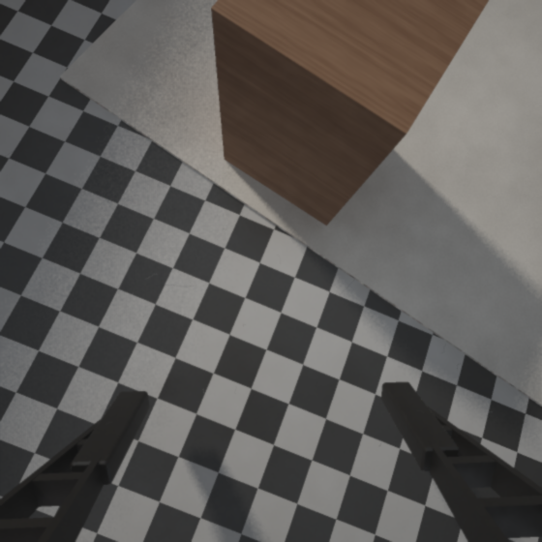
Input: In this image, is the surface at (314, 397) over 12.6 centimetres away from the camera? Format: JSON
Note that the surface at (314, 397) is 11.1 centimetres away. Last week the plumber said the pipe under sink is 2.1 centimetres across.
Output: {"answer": false}
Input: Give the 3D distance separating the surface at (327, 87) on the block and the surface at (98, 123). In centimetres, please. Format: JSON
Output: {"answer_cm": 9.7}
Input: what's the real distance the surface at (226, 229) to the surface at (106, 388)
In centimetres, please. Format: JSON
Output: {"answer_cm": 6.7}
